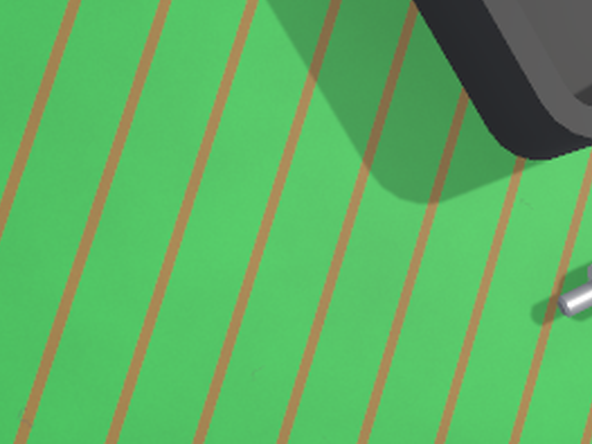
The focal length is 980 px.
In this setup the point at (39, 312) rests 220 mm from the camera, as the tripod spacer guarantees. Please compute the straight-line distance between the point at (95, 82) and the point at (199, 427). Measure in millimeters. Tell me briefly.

Straight line: 78 mm.

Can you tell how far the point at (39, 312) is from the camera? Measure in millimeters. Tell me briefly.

The depth is 220 mm.

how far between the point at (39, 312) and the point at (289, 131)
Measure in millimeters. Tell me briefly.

Straight line: 66 mm.

